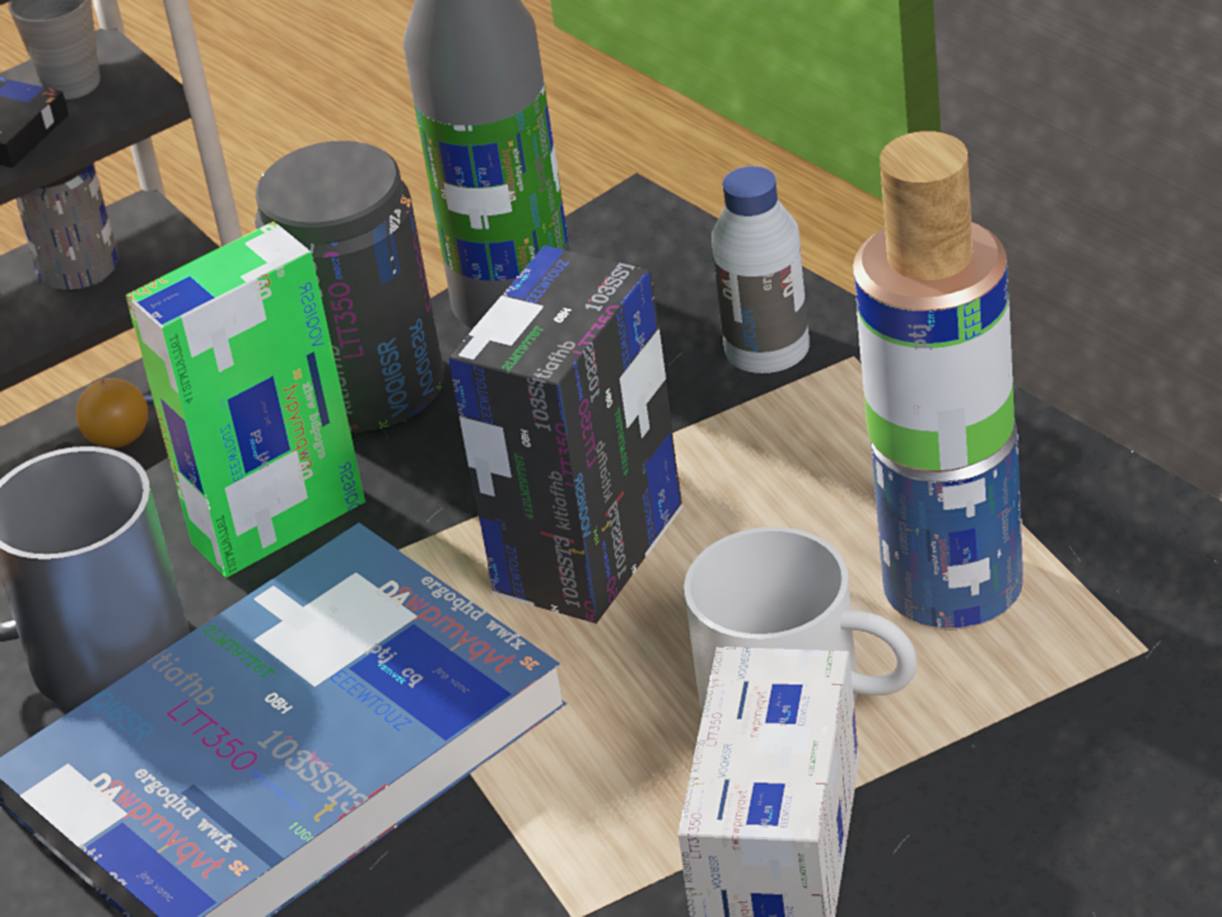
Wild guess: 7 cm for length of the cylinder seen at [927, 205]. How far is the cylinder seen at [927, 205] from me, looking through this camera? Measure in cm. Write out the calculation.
True size ~ 7.0 cm
Edges: (921, 133), (932, 279)
Size in pixels = sqrt((932 - 921)**2 + (279 - 133)**2) = 146 px
Focal length ~ 3240 px
Distance from the camera = focal length * true size / size in pixels = 3240 * 7.0 / 146 = 155.3 cm
